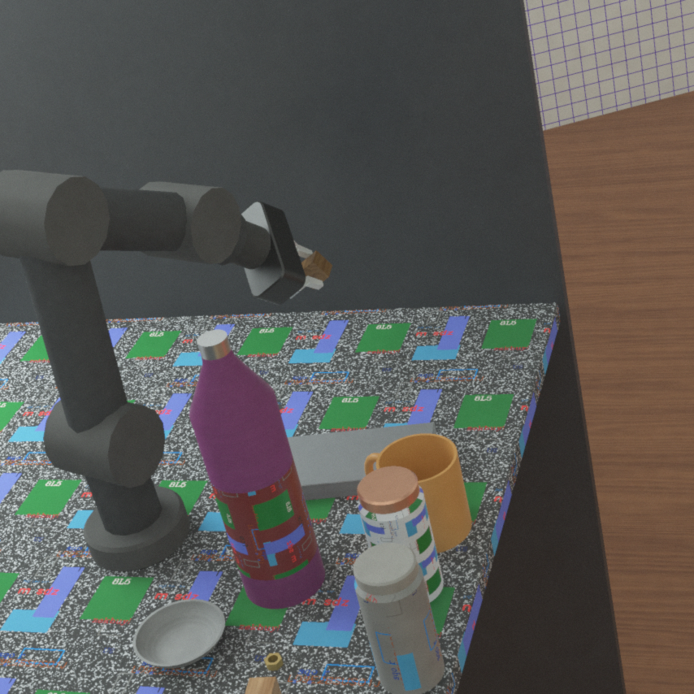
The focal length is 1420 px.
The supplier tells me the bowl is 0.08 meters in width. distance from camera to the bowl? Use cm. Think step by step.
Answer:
Physical size ≈ 8.0 cm (your figure)
Edge pixels: (135, 651), (223, 616)
Apparent size = √((223 - 135)² + (651 - 616)²) = 95 px
Distance = focal length · physical size / apparent size = 1420 · 8.0 / 95 = 119.6 cm
